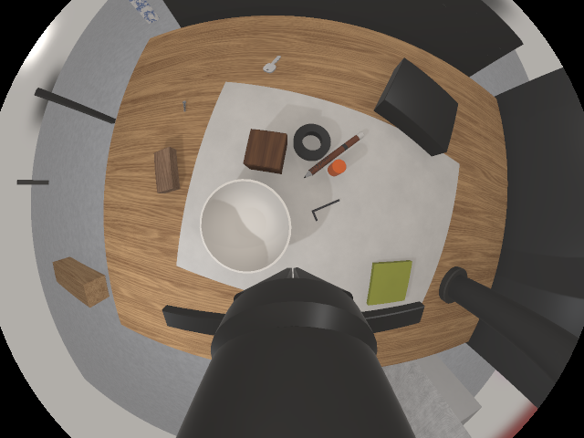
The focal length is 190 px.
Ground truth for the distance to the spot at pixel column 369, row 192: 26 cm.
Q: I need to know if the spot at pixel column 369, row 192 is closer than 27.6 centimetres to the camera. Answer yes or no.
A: yes
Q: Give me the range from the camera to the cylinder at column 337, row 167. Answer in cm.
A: ~22.5 centimetres
